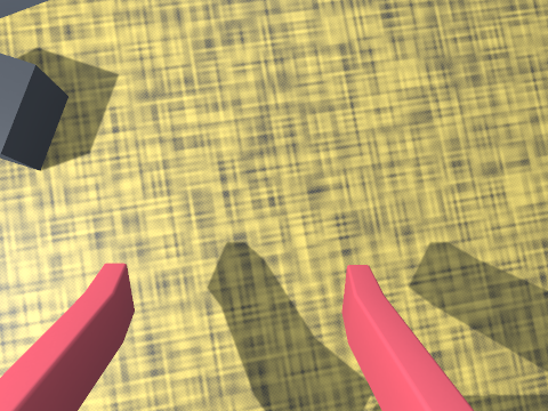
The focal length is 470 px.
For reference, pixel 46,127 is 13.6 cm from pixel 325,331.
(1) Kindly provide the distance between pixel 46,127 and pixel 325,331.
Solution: It's 13.6 cm, as stated.
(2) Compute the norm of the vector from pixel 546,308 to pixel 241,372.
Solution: It comes to 13 cm.
